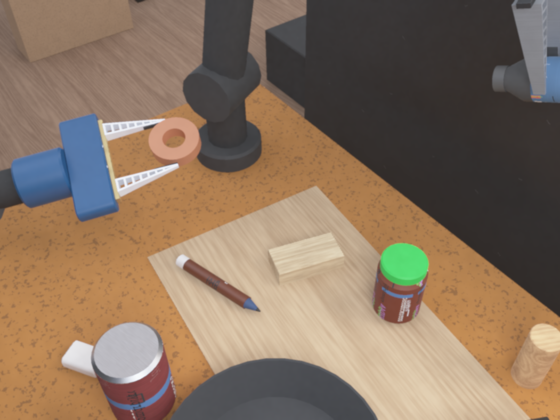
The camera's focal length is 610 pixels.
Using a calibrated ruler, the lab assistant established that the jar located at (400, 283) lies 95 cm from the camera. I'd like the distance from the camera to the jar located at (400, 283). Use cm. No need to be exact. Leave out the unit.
95
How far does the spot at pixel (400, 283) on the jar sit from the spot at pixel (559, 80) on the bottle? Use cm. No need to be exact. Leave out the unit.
38
